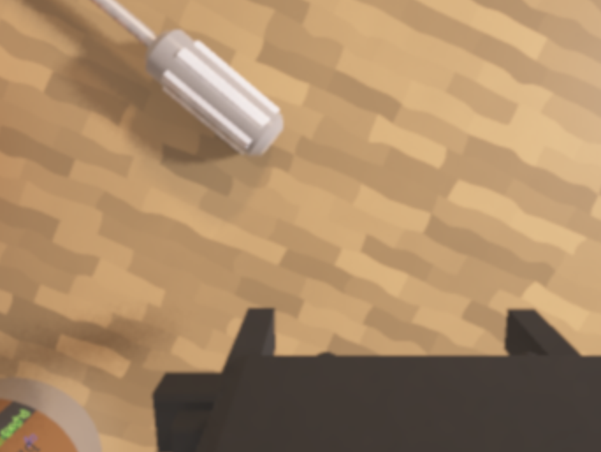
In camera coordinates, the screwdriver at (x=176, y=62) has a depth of 15.5 centimetres.
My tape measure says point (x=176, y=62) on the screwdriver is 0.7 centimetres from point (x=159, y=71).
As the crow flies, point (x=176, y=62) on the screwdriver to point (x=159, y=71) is 0.7 centimetres.
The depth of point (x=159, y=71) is 15.2 centimetres.
